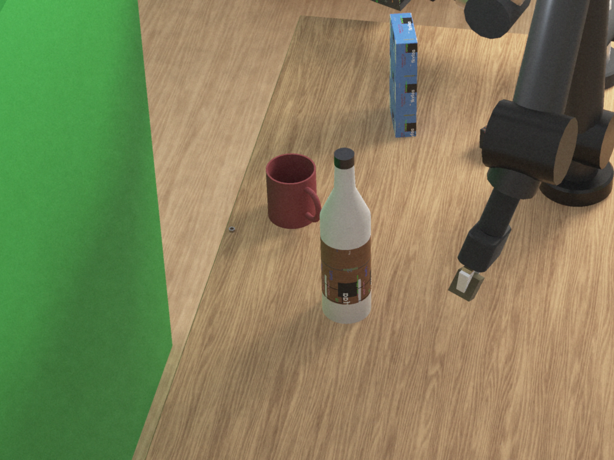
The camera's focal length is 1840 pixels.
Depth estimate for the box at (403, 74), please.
about 3.1 m
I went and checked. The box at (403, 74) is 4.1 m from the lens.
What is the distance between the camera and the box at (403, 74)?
4.1 m
